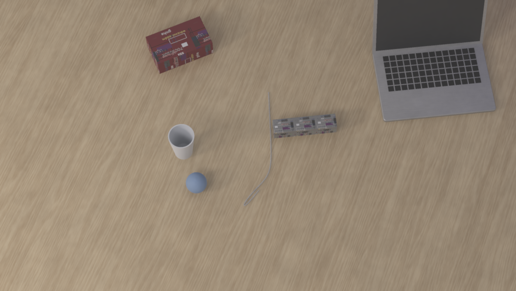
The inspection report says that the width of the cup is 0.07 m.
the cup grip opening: 0.07 m
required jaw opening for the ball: 0.06 m
